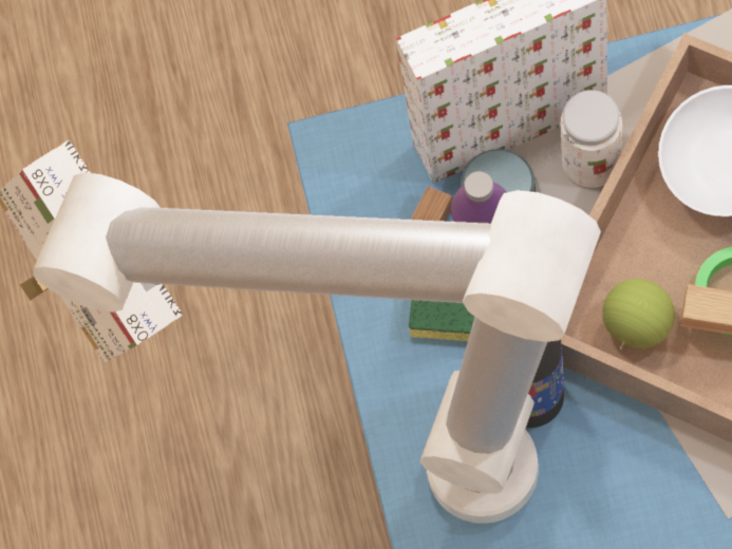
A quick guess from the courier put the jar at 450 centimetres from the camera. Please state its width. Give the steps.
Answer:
Distance ≈ 307.4 cm
Endpoints: (561, 138), (621, 138)
Size in the image = 621 − 561 = 60 px
Focal length ≈ 2760 px
Real size = distance × size in the image / focal length = 307.4 × 60 / 2760 = 6.7 cm
